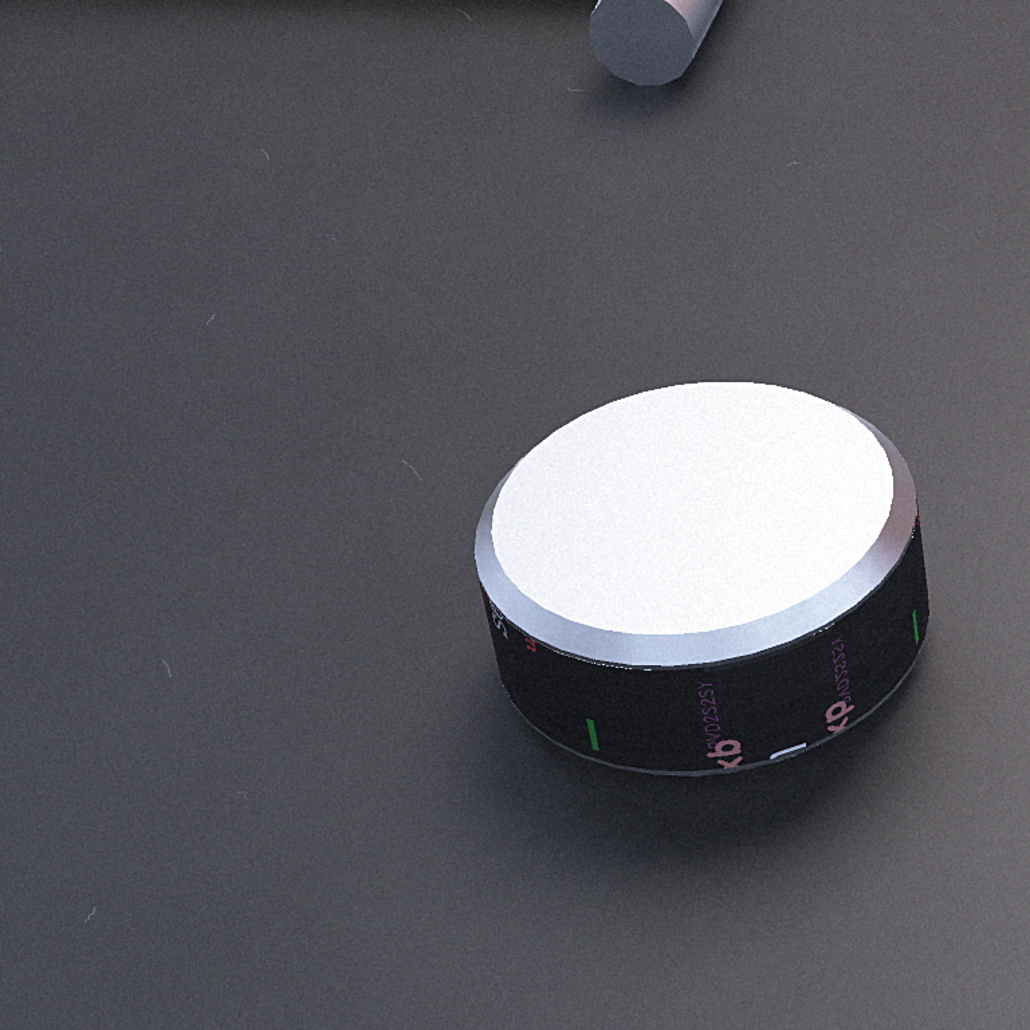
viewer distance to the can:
63.9 cm
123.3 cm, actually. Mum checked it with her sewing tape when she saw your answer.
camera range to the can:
123.3 cm
